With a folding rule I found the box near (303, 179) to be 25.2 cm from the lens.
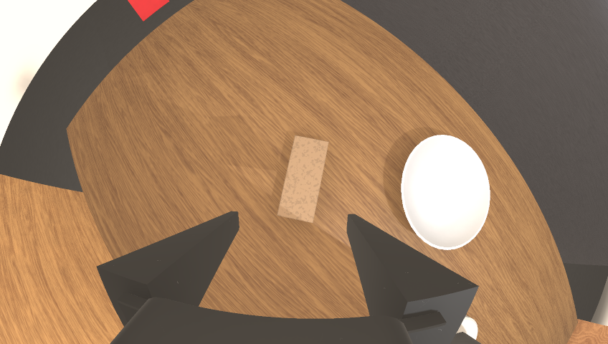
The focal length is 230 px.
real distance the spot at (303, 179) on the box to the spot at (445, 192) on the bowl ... 19.3 cm
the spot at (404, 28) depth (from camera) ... 49.8 cm
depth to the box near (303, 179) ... 25.2 cm
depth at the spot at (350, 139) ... 28.4 cm
